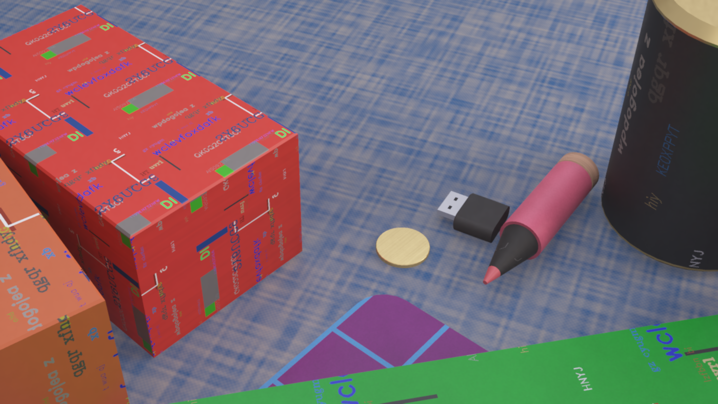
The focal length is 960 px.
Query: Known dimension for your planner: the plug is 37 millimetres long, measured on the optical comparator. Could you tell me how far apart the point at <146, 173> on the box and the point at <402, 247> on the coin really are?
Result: 152 millimetres
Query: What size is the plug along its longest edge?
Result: 37 millimetres
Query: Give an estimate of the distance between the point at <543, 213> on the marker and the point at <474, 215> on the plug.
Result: 39 millimetres
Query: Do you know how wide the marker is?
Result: 24 millimetres
